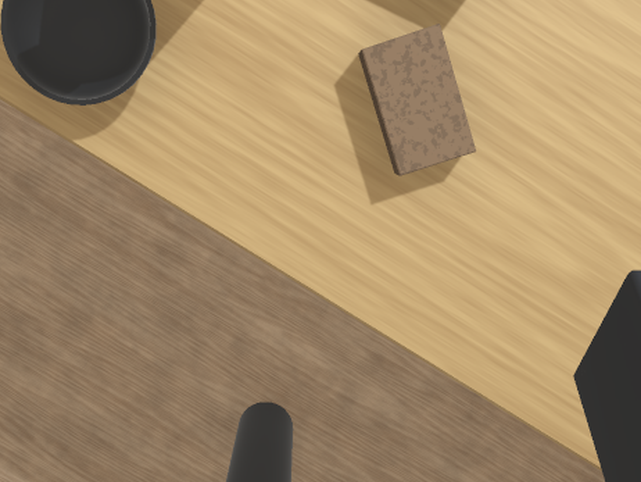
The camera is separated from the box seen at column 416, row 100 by 409 millimetres.
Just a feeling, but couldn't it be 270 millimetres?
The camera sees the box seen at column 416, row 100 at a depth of 409 millimetres.
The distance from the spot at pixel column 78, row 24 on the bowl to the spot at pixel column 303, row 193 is 163 millimetres.
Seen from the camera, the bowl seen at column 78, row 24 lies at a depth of 421 millimetres.
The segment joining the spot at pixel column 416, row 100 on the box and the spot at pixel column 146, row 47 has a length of 155 millimetres.
